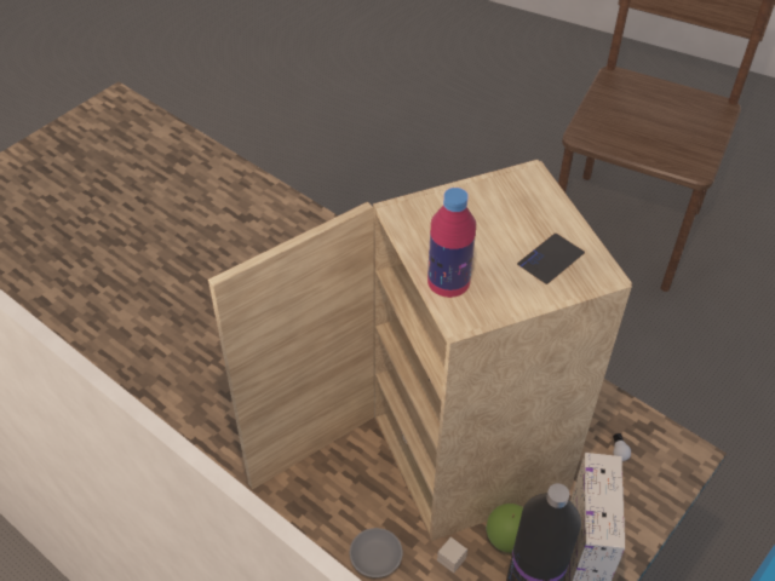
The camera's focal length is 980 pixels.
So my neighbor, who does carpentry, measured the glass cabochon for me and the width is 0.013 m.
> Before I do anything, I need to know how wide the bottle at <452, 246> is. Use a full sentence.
The width of the bottle at <452, 246> is 0.06 m.
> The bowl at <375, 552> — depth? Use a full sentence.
The camera is separated from the bowl at <375, 552> by 1.65 m.
